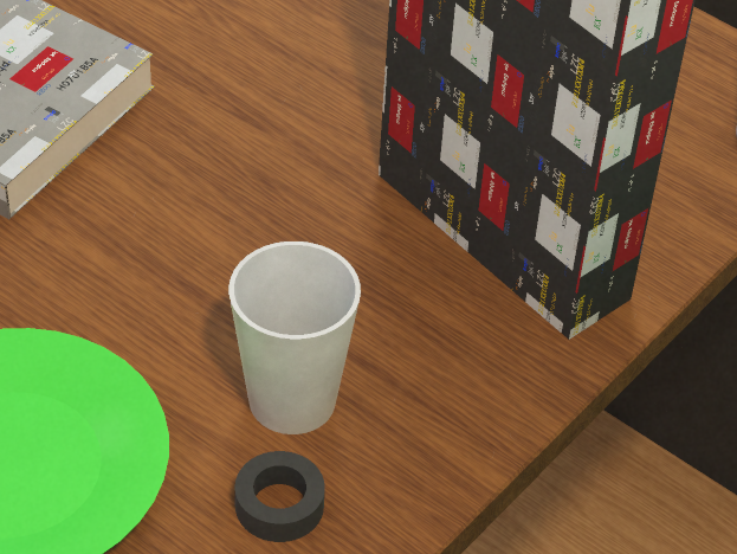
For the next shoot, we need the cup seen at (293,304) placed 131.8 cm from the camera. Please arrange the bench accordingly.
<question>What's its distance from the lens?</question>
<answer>122.7 cm.</answer>
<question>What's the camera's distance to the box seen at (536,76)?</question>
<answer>118.4 cm.</answer>
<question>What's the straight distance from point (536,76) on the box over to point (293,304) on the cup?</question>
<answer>20.7 cm.</answer>
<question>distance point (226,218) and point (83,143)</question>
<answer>12.3 cm.</answer>
